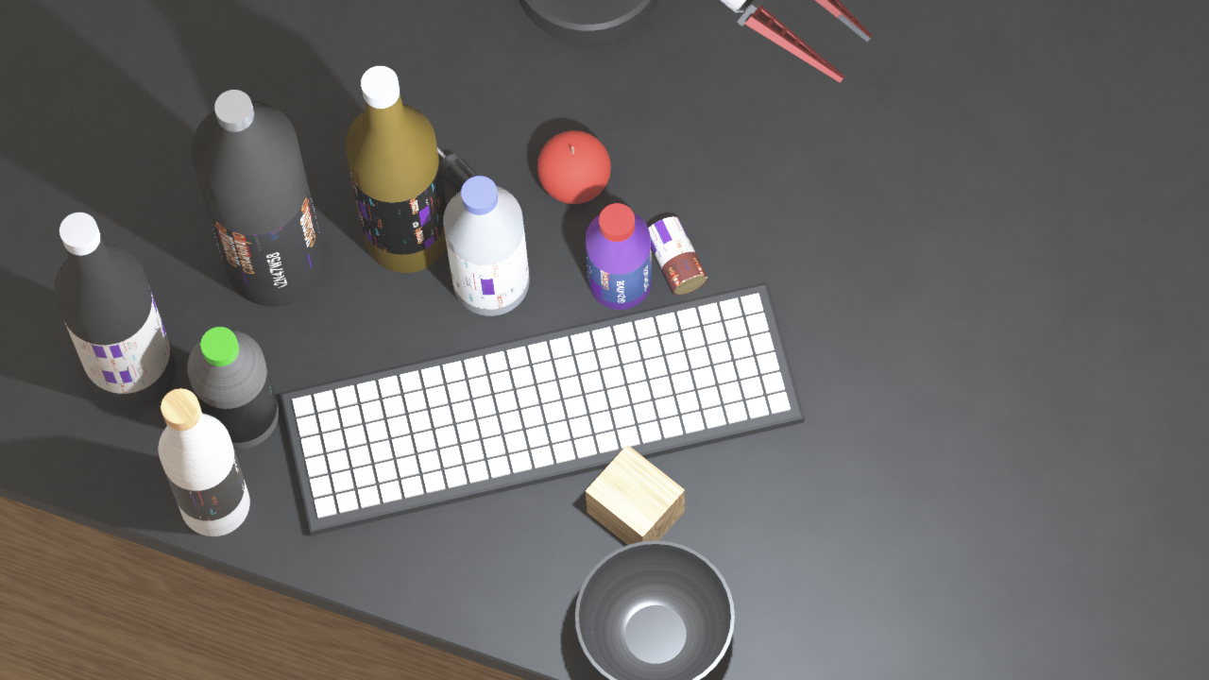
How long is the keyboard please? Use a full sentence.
The longest visible dimension of the keyboard is 0.43 metres.
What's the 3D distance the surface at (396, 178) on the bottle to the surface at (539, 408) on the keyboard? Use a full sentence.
Taking depth into account, the surface at (396, 178) on the bottle and the surface at (539, 408) on the keyboard are 0.25 metres apart.
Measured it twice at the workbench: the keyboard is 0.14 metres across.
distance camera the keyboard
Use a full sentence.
Measured from the camera, the keyboard is 3.42 metres away.
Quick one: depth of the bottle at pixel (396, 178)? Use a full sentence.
Relative to the camera, the bottle at pixel (396, 178) sits at a depth of 3.31 metres.
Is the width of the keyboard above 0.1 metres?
yes
